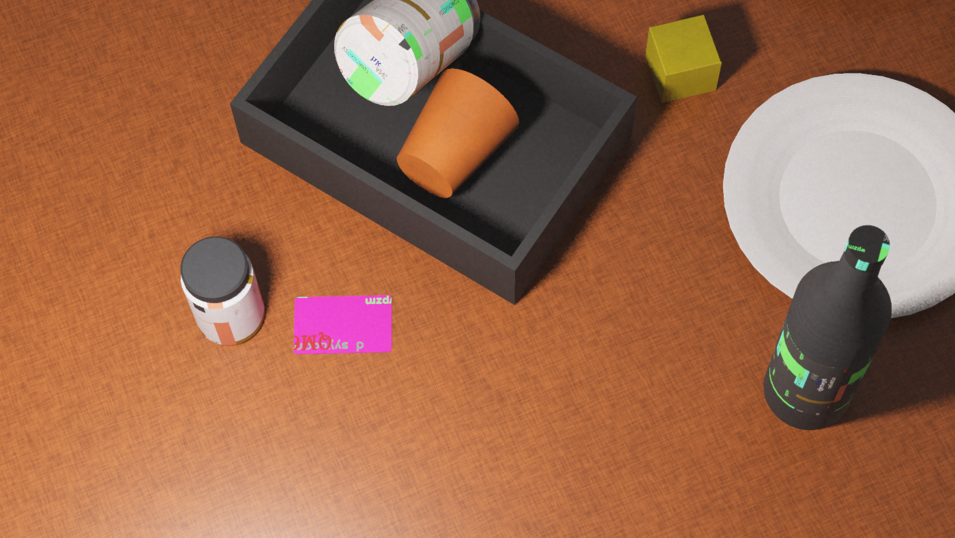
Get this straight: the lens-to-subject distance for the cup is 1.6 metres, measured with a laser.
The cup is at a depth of 1.6 metres.
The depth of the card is 1.61 metres.
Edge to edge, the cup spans 0.07 metres.
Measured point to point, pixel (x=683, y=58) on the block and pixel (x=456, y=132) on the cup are 0.22 metres apart.
